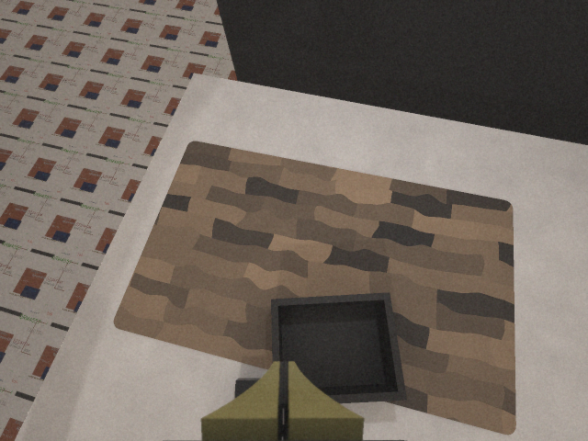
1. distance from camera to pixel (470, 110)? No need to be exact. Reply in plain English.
Estimated at 61 cm.
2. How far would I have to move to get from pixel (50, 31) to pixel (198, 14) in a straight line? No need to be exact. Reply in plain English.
Approximately 85 cm.
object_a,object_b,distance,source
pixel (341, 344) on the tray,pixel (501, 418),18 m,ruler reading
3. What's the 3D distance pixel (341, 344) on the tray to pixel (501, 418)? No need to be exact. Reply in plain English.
About 18 cm, going by the photo. Is 18 m a typo?
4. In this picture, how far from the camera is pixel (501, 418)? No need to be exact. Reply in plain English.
The camera is 31 cm from pixel (501, 418).
